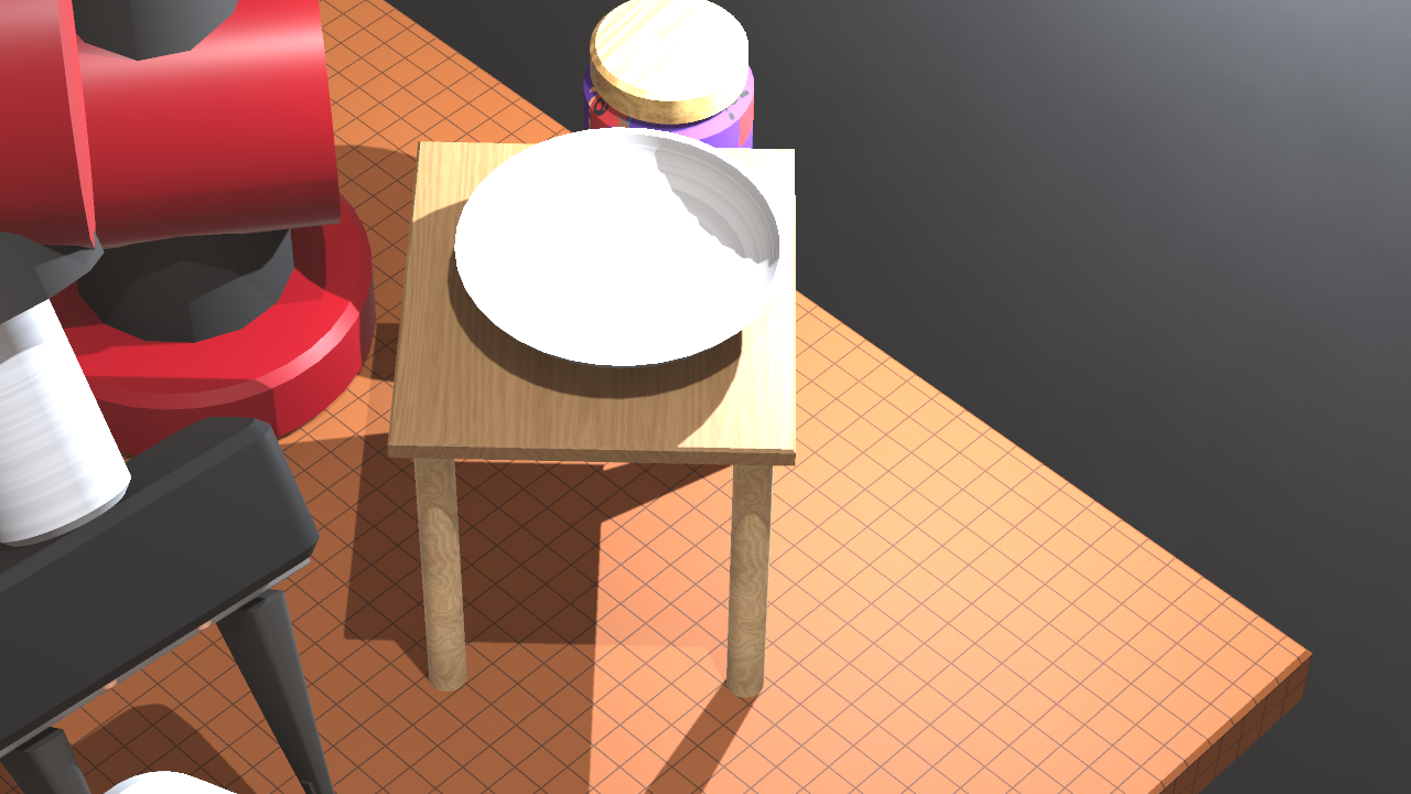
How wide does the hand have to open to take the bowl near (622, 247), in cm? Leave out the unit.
10.9

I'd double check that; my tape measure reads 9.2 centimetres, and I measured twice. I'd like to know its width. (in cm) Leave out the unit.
9.2

